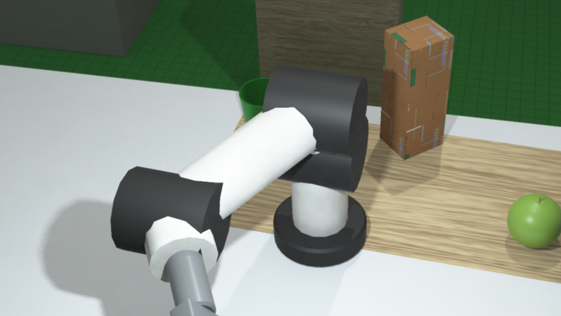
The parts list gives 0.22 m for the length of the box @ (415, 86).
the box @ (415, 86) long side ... 0.22 m
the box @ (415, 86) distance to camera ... 1.33 m
